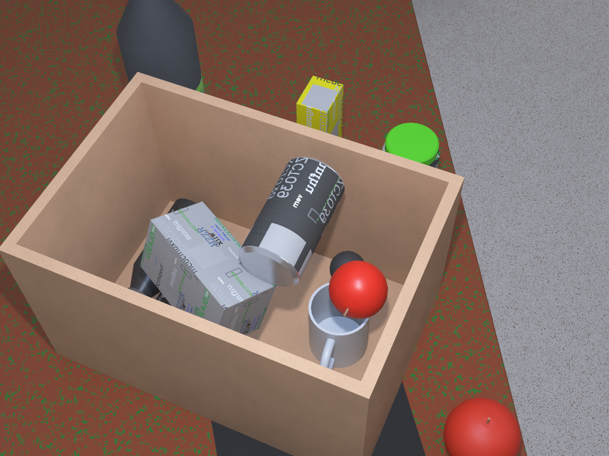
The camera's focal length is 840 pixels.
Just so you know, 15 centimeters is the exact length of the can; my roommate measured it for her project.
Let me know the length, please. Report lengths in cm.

It's 15 centimeters long.

